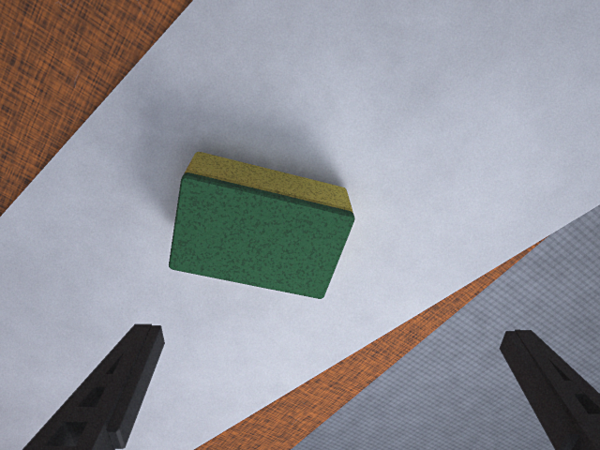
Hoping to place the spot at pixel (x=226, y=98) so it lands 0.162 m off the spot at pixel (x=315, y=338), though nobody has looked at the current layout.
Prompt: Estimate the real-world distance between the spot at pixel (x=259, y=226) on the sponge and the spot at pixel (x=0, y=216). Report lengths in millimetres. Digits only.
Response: 169

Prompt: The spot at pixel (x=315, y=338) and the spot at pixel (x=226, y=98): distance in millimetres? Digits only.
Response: 188

